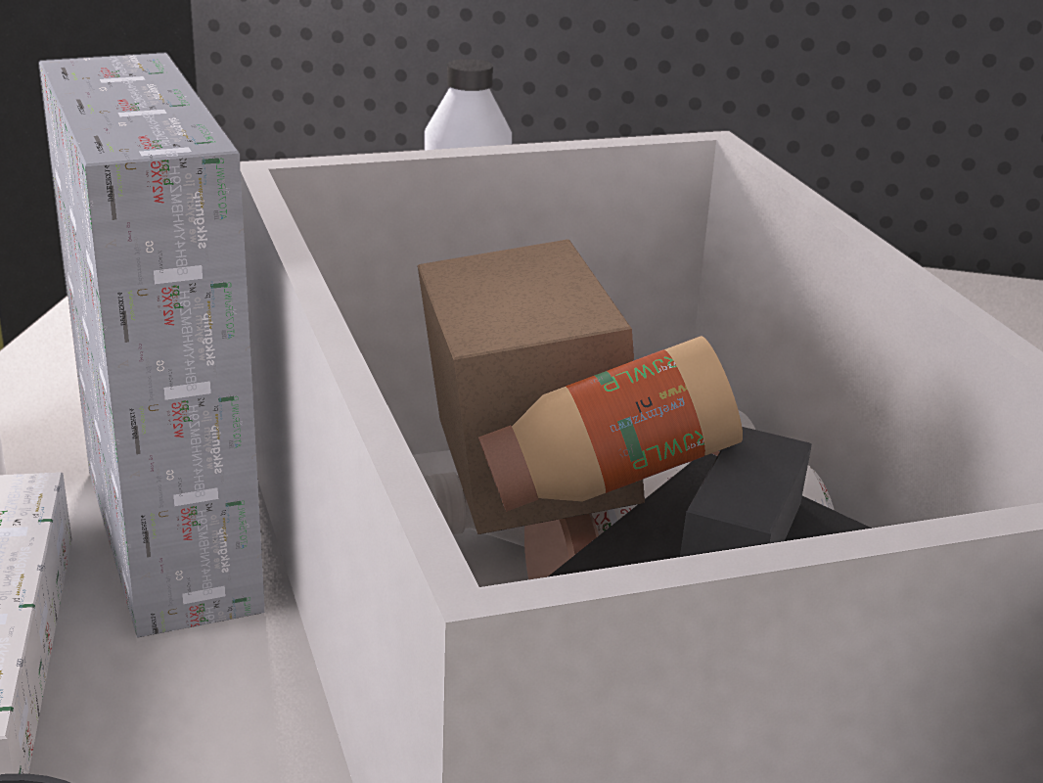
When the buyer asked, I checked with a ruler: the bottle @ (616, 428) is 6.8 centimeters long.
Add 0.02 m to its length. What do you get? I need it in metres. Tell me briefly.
Going by the figure you gave, it's 0.088 m.
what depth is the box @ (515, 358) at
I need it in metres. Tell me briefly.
The camera is 0.41 m from the box @ (515, 358).
